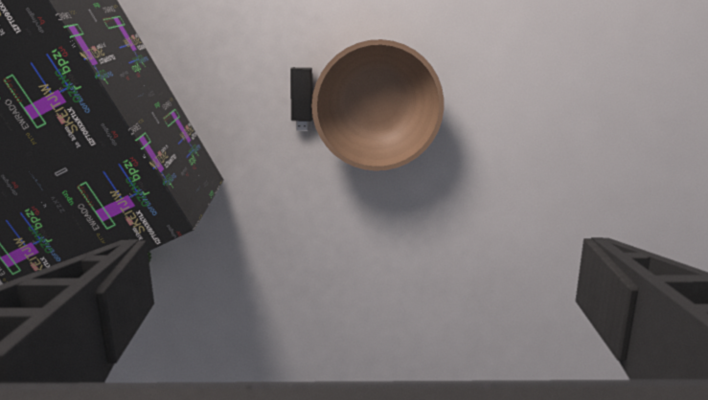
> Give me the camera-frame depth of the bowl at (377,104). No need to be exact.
About 40 centimeters.
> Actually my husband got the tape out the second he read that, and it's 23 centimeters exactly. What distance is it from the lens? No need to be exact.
You said it's 23 centimeters.
